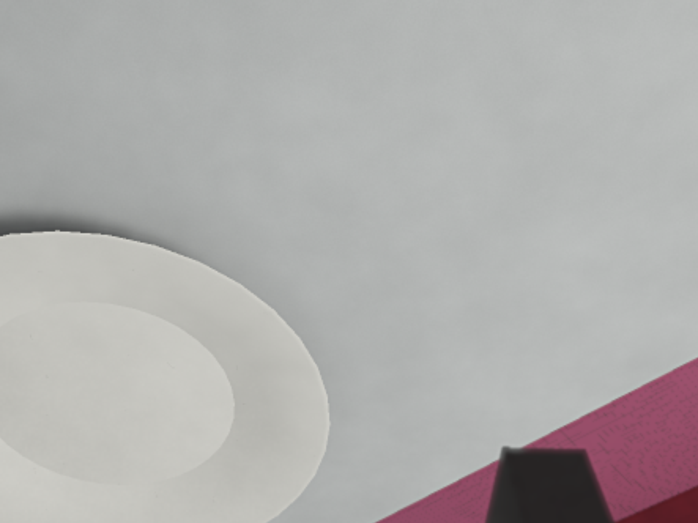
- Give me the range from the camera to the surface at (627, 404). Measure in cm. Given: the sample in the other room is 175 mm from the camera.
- 146.3 centimeters
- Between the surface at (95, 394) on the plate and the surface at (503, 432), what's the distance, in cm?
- 24.6 centimeters
